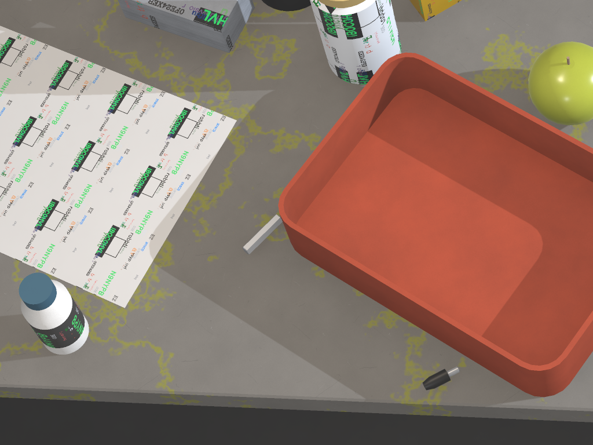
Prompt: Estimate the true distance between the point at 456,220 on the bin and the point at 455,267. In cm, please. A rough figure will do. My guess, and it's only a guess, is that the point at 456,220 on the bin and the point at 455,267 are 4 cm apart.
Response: 5 cm

